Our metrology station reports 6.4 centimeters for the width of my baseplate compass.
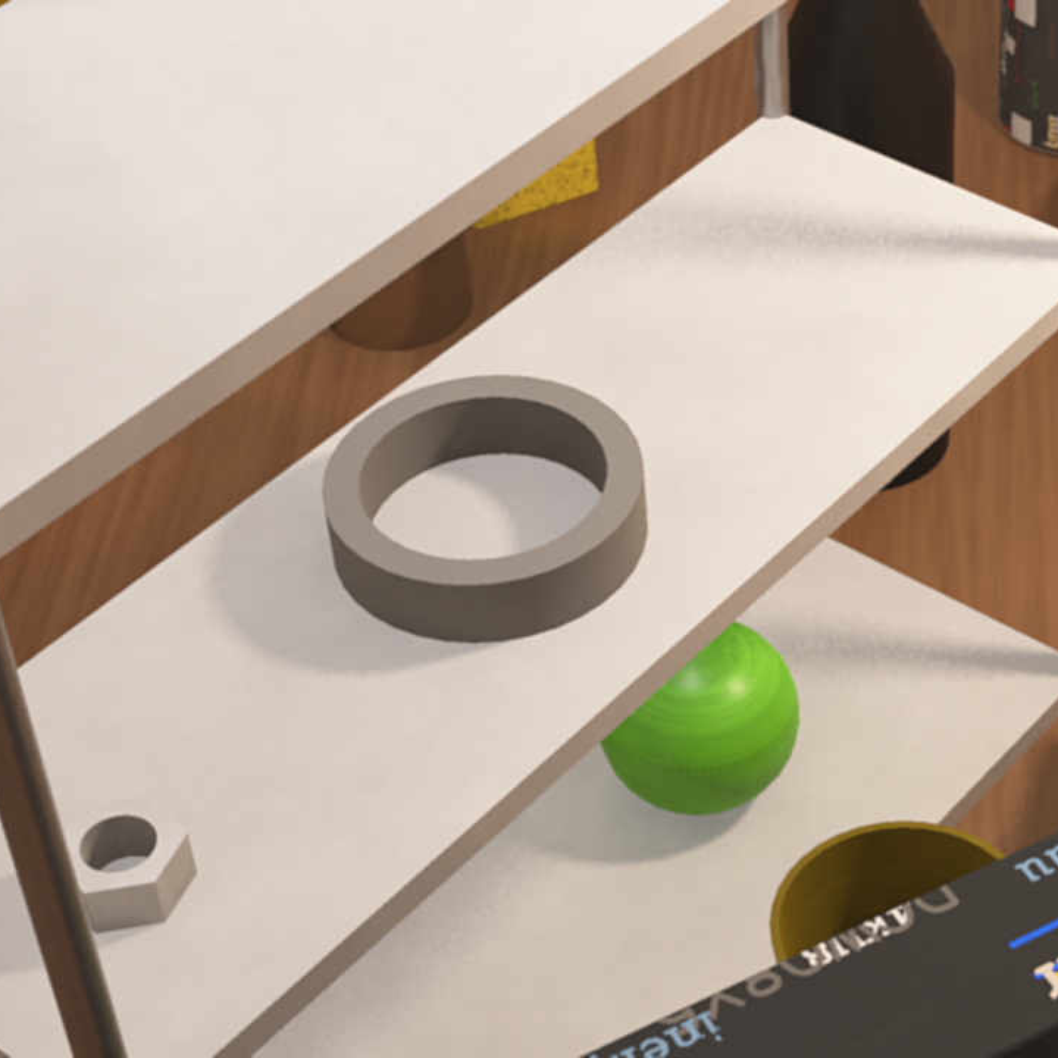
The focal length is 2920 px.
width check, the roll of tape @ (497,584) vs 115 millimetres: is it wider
no

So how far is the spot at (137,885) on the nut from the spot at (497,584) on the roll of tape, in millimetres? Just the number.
140

